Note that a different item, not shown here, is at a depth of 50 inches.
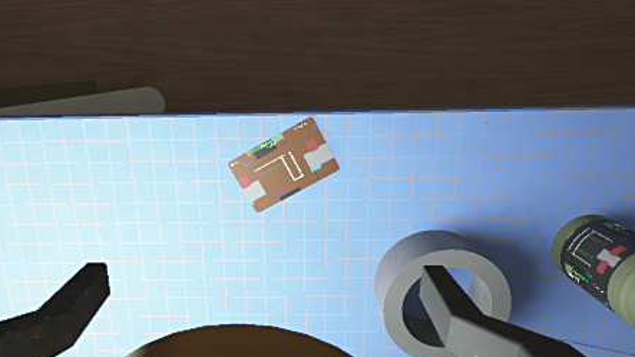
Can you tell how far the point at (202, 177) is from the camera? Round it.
16 inches
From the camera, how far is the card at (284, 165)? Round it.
16 inches
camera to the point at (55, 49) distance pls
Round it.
48 inches
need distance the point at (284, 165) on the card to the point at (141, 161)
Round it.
5 inches
